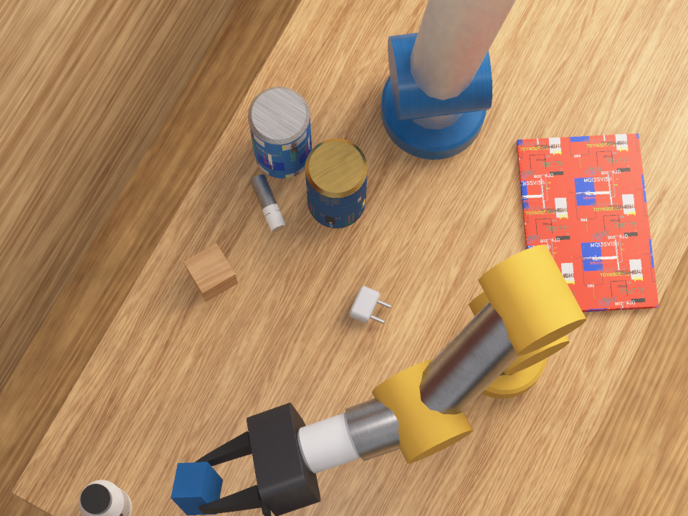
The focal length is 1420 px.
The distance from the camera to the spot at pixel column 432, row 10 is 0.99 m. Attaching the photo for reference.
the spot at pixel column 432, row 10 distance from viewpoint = 0.99 m
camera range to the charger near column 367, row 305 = 1.25 m
